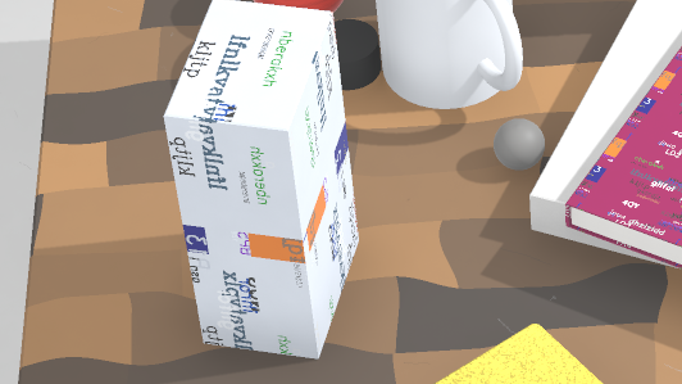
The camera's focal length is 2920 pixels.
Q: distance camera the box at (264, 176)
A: Depth: 1.46 meters.
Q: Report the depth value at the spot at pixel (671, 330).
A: Roughly 1.54 meters.
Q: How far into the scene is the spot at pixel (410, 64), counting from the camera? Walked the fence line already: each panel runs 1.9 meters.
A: 1.66 meters, roughly.
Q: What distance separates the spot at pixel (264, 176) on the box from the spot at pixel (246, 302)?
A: roughly 0.1 meters
